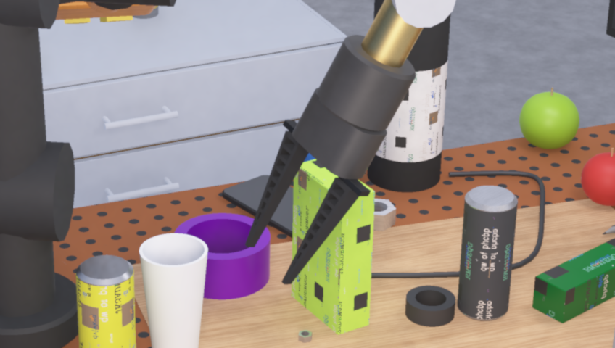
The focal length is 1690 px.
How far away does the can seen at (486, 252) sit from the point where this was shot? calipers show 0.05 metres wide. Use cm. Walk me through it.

True size = 5.0 cm (given)
Edges: (461, 251), (512, 255)
Apparent size = √((512 − 461)² + (255 − 251)²) = 51 px
Depth = focal length × true size / apparent size = 1690 × 5.0 / 51 = 165.7 cm
